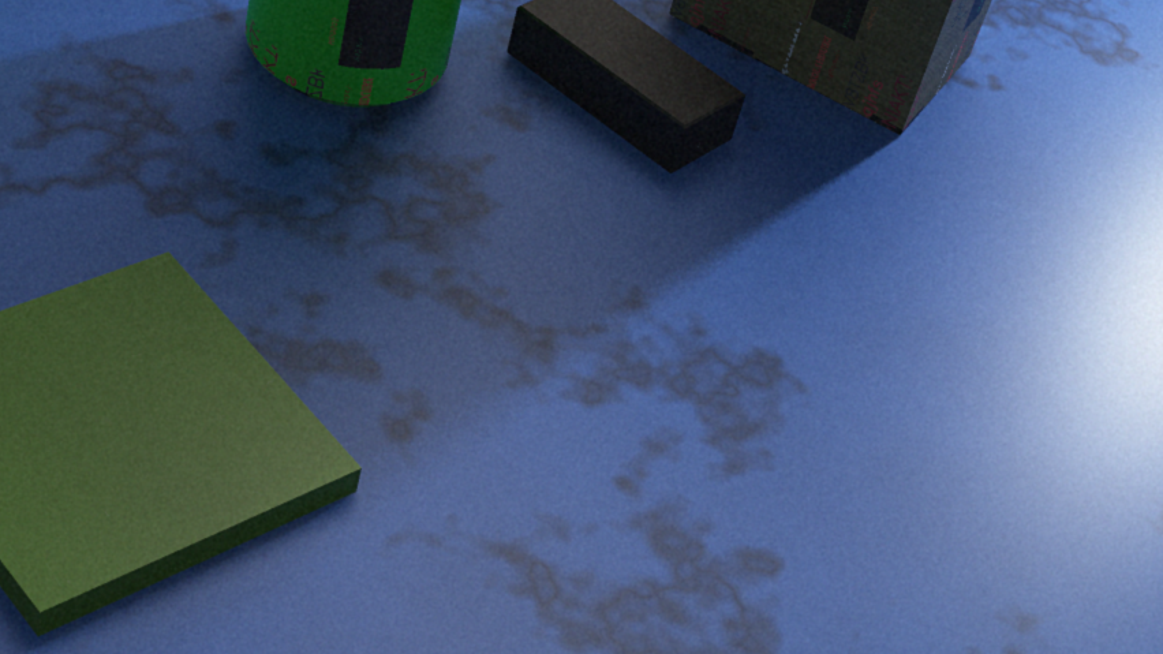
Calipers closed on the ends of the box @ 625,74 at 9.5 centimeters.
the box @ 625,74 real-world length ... 9.5 centimeters
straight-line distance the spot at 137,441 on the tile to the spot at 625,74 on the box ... 26.1 centimeters
